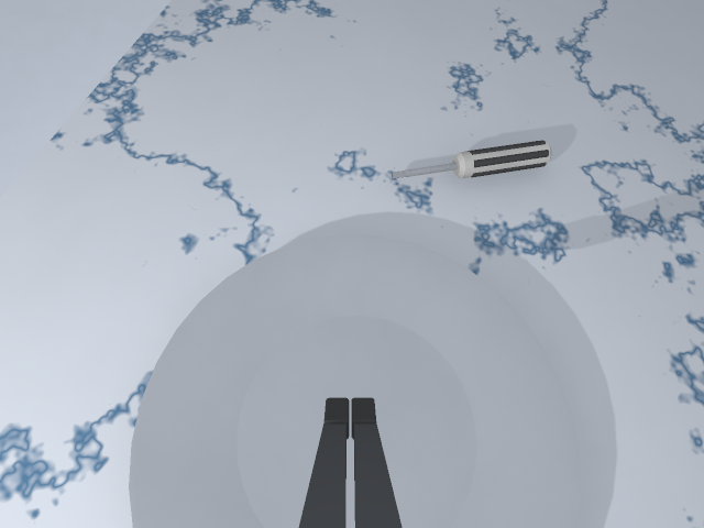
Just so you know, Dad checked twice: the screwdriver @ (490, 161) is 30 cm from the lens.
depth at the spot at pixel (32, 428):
22.9 cm
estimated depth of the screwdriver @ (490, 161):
30 cm
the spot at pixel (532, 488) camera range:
21.7 cm
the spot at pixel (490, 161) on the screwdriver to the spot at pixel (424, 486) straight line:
21.6 cm
